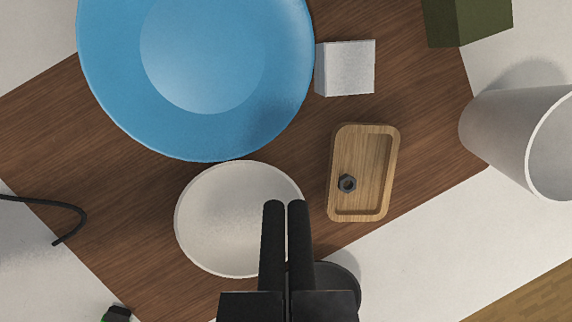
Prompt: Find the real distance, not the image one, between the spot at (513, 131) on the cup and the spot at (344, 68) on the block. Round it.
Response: 13 cm or so.

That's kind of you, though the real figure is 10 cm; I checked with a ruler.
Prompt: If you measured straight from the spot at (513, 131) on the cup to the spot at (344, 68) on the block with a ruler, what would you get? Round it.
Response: 10 cm

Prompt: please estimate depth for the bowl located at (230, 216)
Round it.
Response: It's 22 cm away.

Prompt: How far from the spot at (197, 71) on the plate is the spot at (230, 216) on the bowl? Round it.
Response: I get 10 cm.

